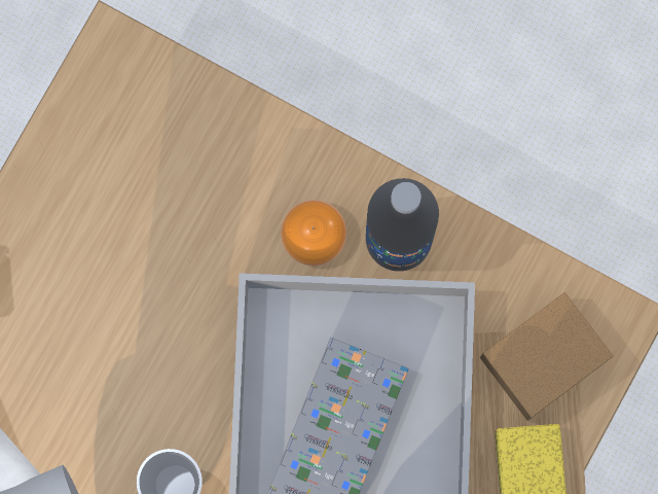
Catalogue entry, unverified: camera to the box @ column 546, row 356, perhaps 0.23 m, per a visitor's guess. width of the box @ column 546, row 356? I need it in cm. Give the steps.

Distance from the camera ≈ 262.4 cm
Opposite edges: (502, 388), (588, 324)
Size in pixels = √((588 - 502)² + (388 - 324)²) = 107 px
Focal length ≈ 2370 px
True size = distance from the camera × size in pixels / focal length = 262.4 × 107 / 2370 = 11.8 cm
